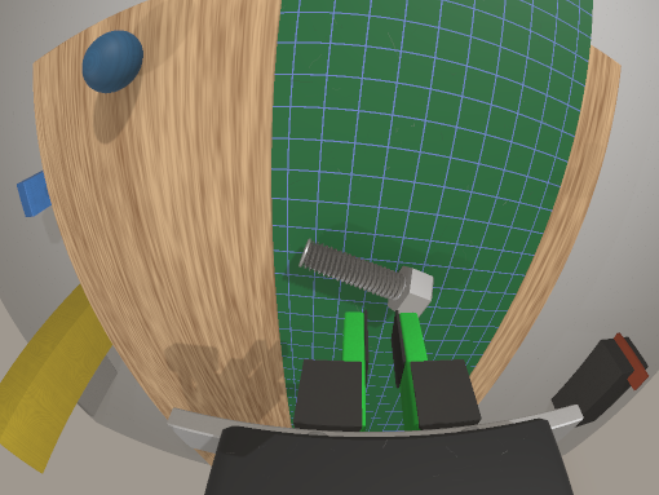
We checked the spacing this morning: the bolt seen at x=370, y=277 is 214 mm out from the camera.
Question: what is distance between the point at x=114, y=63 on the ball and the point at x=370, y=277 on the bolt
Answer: 252 mm

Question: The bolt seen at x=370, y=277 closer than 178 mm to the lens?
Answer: no

